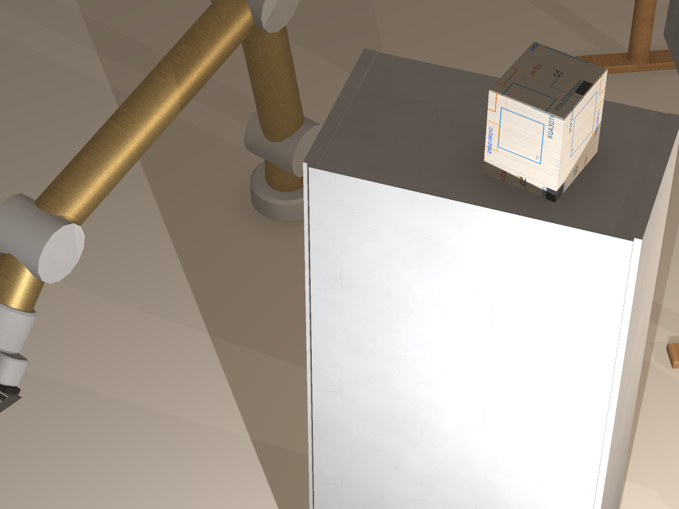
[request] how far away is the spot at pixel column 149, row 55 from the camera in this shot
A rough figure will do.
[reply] The camera is 250 cm from the spot at pixel column 149, row 55.
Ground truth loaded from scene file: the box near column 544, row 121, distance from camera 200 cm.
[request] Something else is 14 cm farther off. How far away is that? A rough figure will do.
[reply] That comes to 214 cm.
